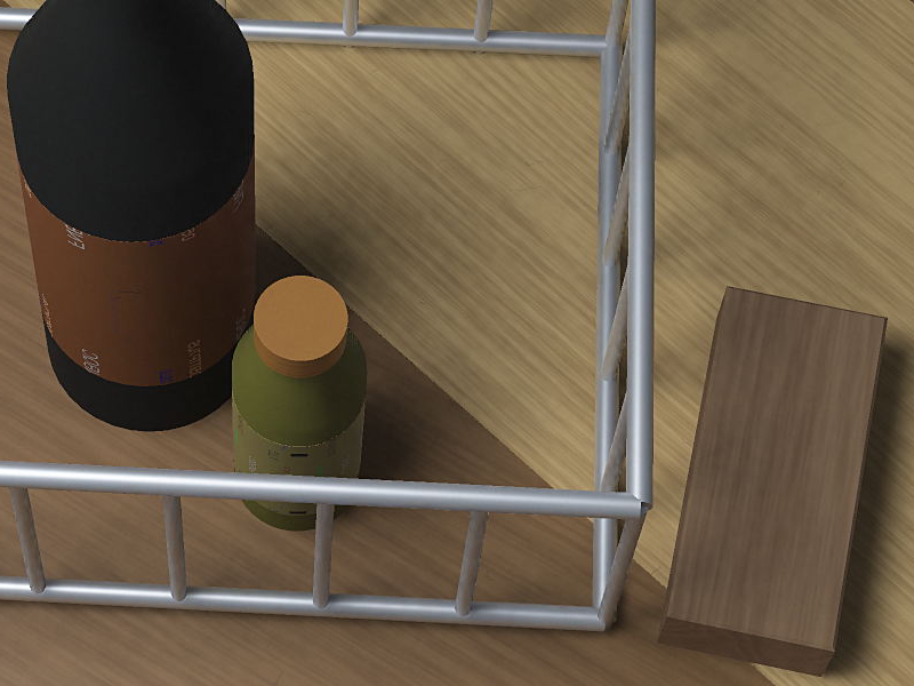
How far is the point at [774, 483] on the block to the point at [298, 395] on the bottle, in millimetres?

The distance is about 182 mm.

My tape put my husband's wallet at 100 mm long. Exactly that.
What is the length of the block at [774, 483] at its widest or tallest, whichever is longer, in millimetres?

close to 131 mm

